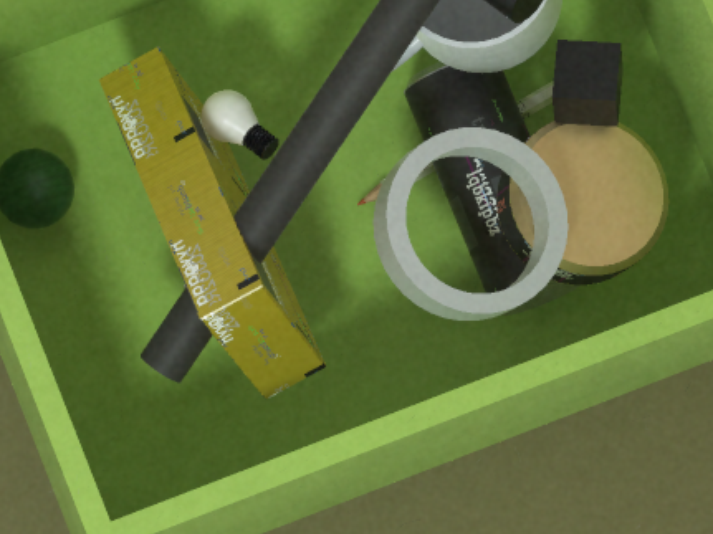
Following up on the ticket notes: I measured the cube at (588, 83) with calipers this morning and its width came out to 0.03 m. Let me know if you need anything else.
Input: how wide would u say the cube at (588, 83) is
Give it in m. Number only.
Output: 0.03
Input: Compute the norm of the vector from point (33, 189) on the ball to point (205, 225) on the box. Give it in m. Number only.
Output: 0.12
